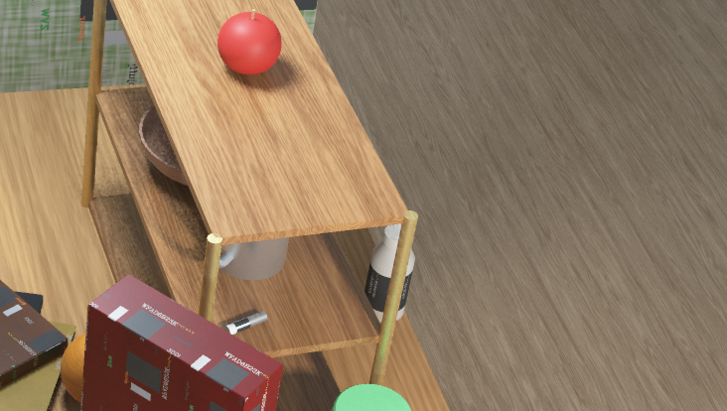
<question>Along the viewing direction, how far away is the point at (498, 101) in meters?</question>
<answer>3.59 metres</answer>
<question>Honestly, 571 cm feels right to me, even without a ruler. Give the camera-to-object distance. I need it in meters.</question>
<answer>3.59 metres</answer>
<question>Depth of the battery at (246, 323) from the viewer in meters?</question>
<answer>1.8 metres</answer>
